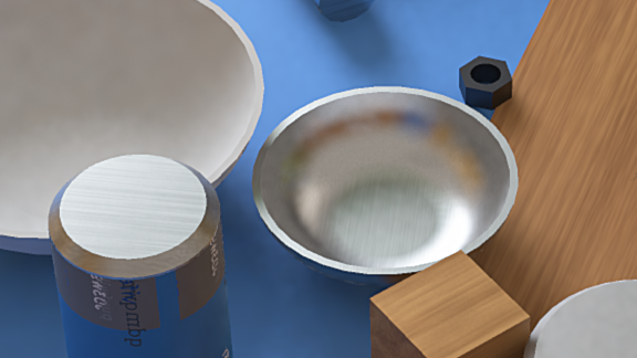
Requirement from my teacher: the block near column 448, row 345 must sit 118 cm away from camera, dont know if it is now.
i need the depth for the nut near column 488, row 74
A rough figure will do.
99 cm
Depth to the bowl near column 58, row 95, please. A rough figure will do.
99 cm
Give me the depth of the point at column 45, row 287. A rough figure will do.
92 cm
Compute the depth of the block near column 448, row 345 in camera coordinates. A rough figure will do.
84 cm
